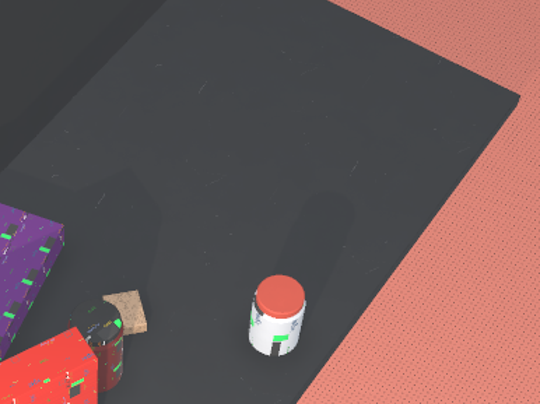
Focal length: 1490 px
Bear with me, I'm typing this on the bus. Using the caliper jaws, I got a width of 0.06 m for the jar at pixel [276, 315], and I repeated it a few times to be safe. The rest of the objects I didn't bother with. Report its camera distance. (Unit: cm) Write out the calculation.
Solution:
Real span: about 6.0 cm (as stated)
Opposite edges: (252, 311), (301, 319)
Span in the image = sqrt((301 - 252)^2 + (319 - 311)^2) = 50 px
Distance = focal length * real span / span in the image = 1490 * 6.0 / 50 = 178.8 cm
